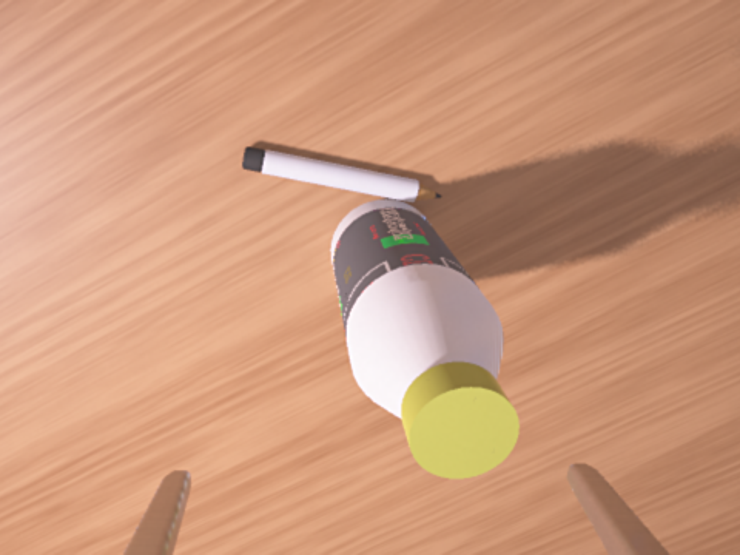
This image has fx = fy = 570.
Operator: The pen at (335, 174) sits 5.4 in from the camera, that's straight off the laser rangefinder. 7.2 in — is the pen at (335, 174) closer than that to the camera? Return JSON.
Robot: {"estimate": true}
